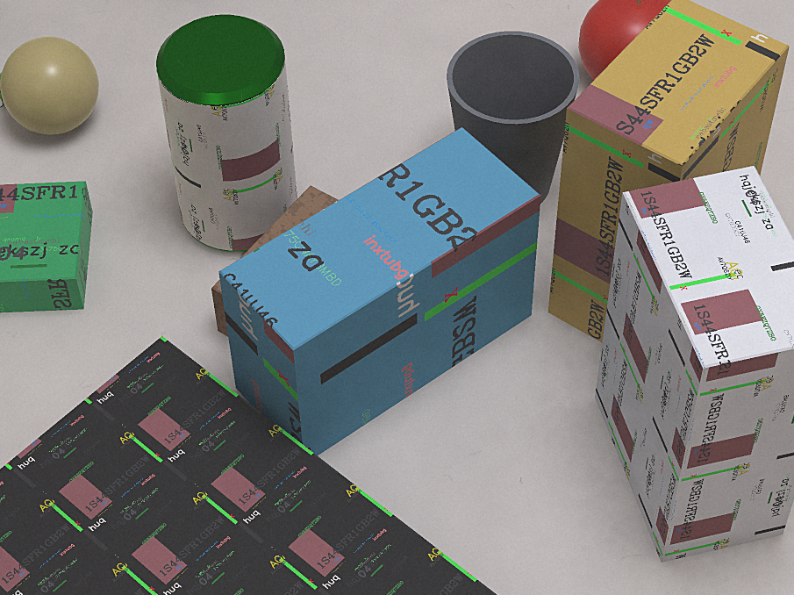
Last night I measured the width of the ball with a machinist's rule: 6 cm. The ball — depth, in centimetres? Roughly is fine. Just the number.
104
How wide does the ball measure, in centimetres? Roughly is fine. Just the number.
6
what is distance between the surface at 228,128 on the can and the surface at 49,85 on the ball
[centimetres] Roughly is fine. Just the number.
16
